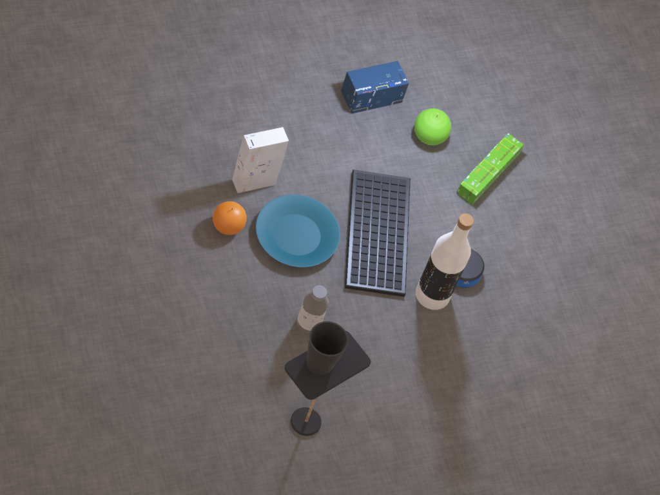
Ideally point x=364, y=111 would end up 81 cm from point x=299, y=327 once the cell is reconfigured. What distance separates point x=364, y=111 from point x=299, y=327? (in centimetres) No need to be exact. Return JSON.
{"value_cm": 59}
